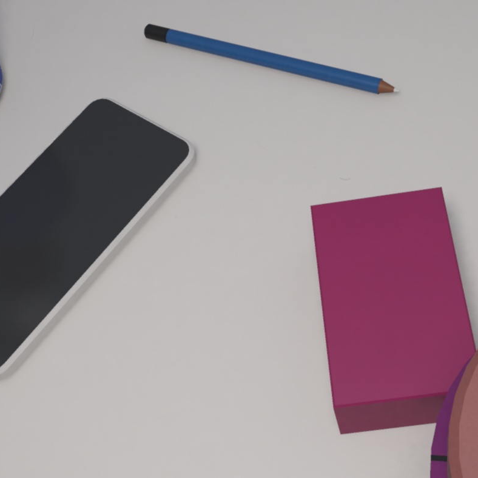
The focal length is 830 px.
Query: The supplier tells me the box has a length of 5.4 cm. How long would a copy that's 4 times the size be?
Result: That comes to 21.6 cm.
